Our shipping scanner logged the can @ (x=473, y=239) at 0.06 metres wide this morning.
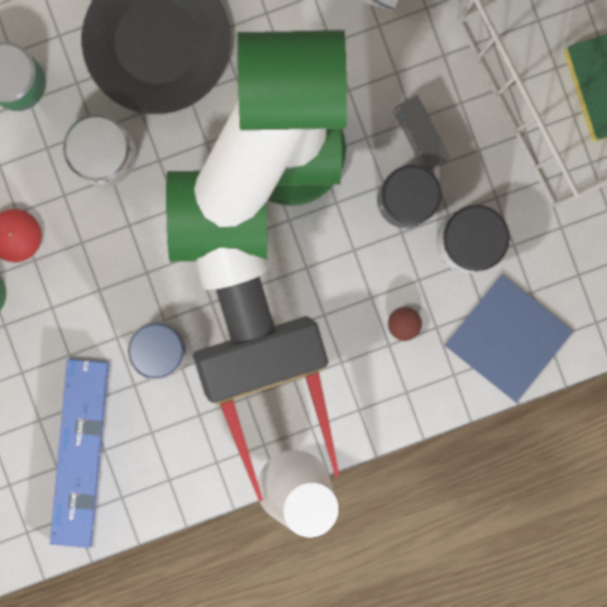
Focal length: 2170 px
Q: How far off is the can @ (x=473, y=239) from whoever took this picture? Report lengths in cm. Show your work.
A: Physical size = 6.0 cm (your figure)
Edge pixels: (436, 239), (508, 239)
Size in pixels = 508 - 436 = 72 px
Depth = focal length × physical size / size in pixels = 2170 × 6.0 / 72 = 180.8 cm
